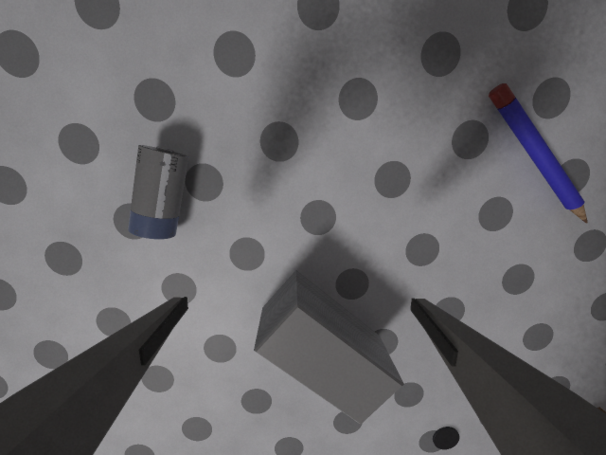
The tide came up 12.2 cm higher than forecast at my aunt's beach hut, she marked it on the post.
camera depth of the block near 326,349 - 15 cm
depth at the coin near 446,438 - 22.8 cm
